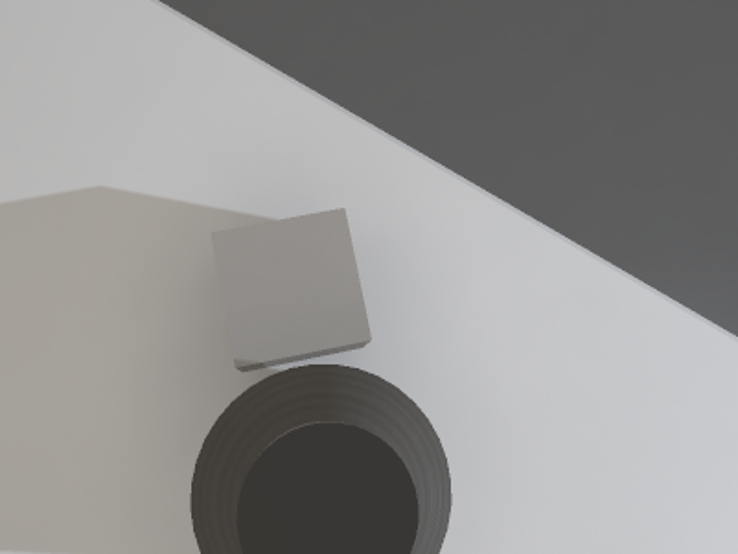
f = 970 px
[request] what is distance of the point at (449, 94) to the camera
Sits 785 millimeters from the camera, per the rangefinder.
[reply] 785 millimeters
